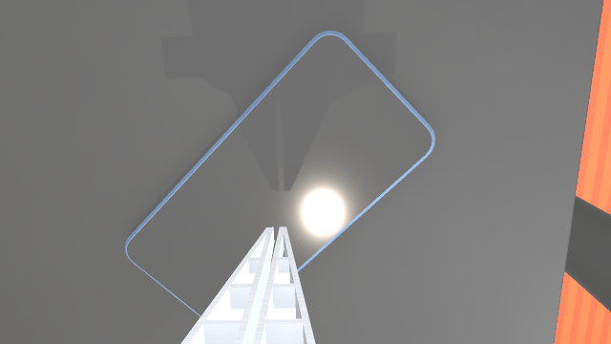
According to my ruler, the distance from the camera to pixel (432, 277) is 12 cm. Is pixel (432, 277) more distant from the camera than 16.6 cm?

No

